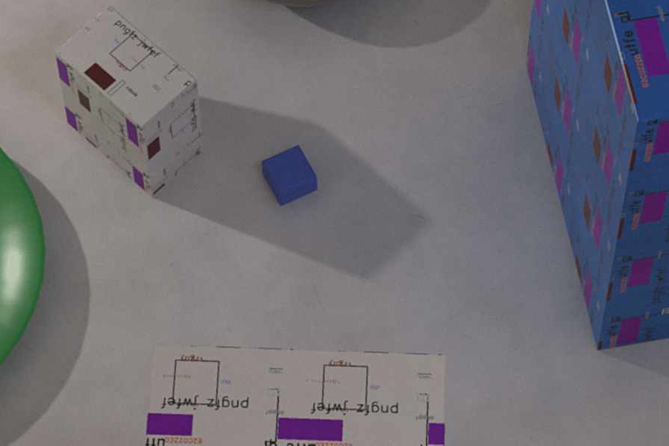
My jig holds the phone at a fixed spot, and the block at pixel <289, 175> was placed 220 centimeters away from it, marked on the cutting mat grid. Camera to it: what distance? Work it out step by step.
Distance from the camera = 220.0 cm (from the question)
Answer: 220.0 cm
